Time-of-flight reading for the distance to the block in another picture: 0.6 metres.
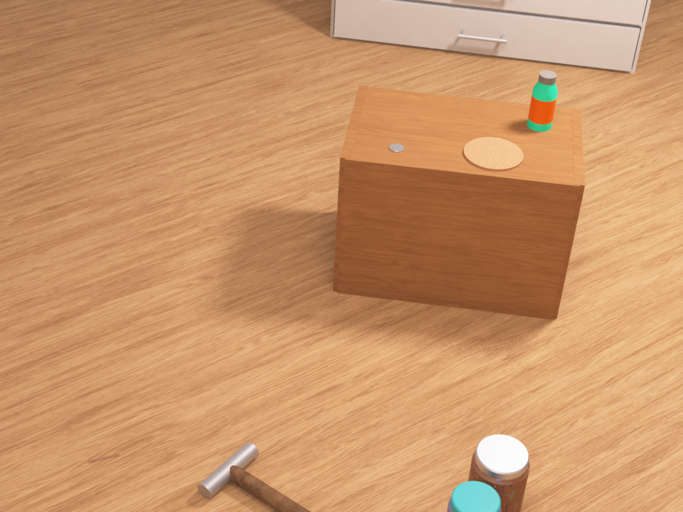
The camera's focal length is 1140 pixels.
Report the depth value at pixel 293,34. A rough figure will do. about 2.9 metres
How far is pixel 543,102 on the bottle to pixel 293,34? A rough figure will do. about 1.1 metres
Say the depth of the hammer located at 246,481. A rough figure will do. about 1.7 metres
